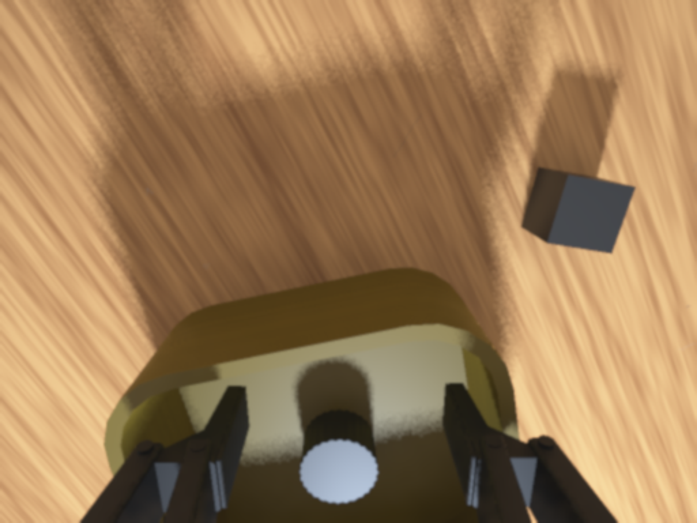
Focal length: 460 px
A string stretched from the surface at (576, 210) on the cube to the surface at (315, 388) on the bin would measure 12.2 cm.
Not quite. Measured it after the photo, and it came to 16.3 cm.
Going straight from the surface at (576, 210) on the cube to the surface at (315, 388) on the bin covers 16.3 cm.
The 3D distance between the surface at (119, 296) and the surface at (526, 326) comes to 22.2 cm.
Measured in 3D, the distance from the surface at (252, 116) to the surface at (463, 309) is 13.4 cm.
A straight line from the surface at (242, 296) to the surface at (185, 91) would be 10.5 cm long.
